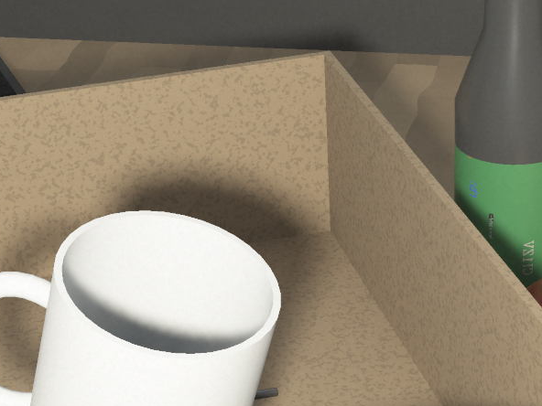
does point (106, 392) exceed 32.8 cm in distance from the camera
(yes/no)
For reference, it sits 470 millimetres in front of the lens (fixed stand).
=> yes
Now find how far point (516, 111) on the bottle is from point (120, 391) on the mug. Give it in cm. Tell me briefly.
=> Straight line: 23.6 cm.
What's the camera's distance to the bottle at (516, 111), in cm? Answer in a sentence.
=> The depth is 63.1 cm.
